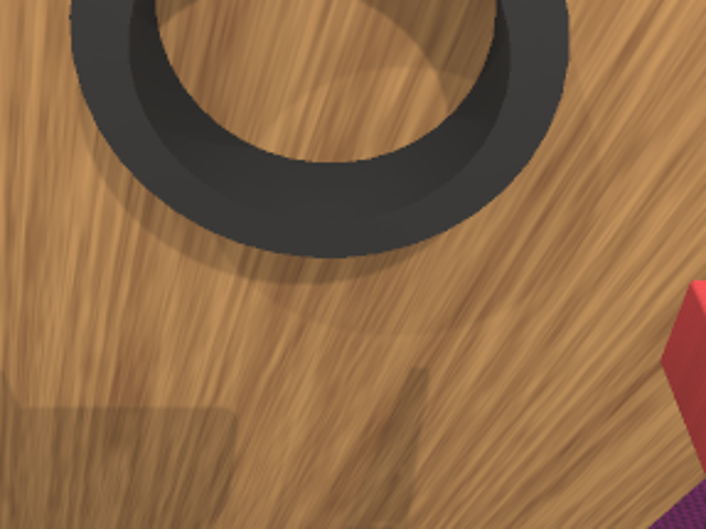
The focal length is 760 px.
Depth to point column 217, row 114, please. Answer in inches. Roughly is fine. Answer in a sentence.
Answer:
Point column 217, row 114 is at a depth of 7 inches.
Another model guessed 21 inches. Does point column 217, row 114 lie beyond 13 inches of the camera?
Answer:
no
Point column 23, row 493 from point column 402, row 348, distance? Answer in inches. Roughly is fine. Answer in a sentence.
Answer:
A straight line from point column 23, row 493 to point column 402, row 348 would be 7 inches long.
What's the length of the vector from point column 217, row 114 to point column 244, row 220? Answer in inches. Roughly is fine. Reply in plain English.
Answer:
Straight-line distance, point column 217, row 114 to point column 244, row 220: 1 inch.
